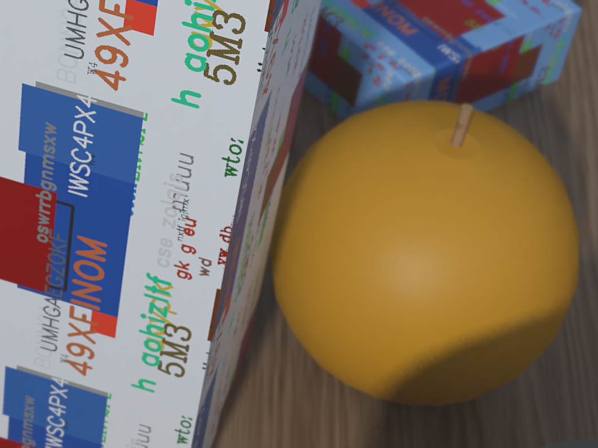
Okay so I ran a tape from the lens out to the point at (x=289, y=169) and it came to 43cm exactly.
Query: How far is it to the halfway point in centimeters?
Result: 21.5
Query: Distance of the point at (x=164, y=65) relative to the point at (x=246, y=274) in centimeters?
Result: 7.7
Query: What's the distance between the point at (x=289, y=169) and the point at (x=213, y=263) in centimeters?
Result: 15.4
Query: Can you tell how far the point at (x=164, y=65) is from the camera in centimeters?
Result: 25.3
